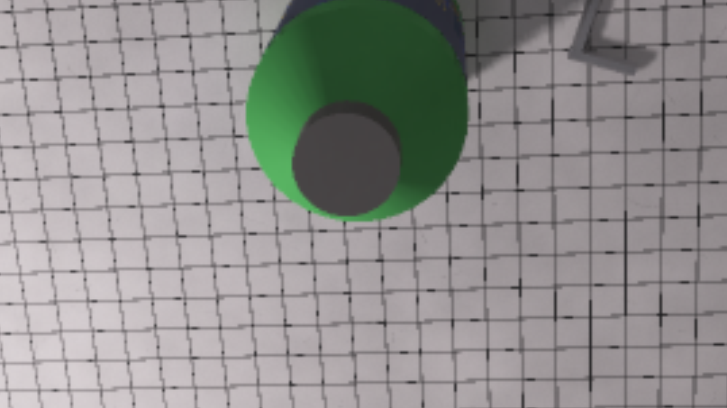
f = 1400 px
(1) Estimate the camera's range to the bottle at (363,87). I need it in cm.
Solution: 40.1
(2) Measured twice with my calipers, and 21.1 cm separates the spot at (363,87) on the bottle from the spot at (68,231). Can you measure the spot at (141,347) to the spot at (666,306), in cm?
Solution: 21.6
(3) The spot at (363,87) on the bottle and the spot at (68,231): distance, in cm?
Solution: 21.1
